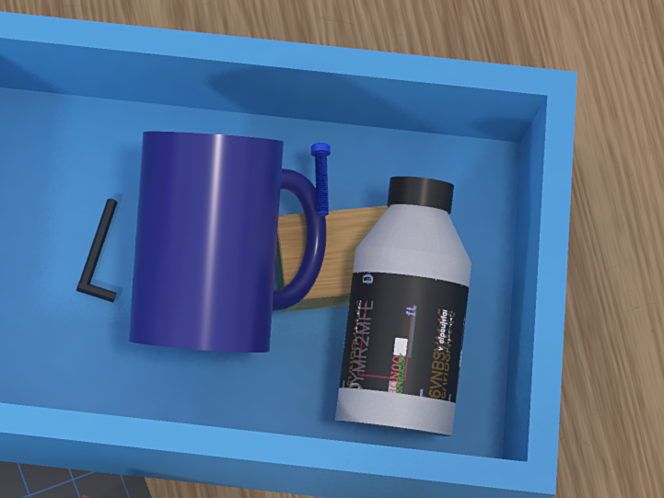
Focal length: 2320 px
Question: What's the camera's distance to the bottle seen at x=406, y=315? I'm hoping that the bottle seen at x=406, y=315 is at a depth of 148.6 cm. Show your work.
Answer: Physical size ≈ 5.3 cm
Endpoints: (350, 297), (465, 311)
Size in the image = sqrt((465 - 350)^2 + (311 - 297)^2) = 116 px
Depth = focal length * physical size / size in the image = 2320 * 5.3 / 116 = 106.0 cm
